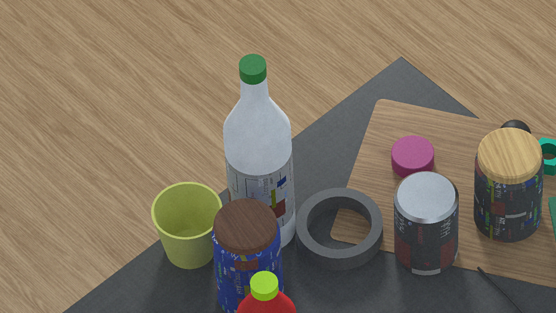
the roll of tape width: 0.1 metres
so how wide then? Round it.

0.1 metres

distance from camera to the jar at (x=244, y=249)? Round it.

3.3 metres

